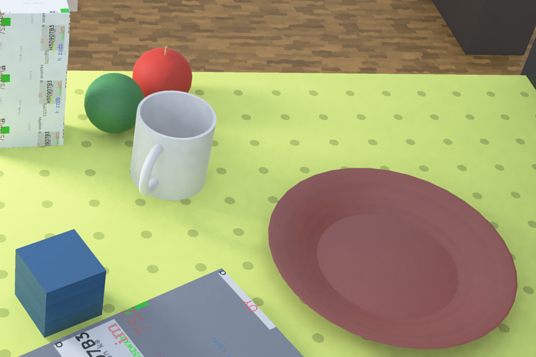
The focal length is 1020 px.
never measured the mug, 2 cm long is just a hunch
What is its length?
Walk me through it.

Distance from the camera ≈ 106.4 cm
Opposite edges: (162, 198), (180, 91)
Size in pixels = √((180 - 162)² + (198 - 91)²) = 109 px
Real size = distance from the camera × size in pixels / focal length = 106.4 × 109 / 1020 = 11.4 cm
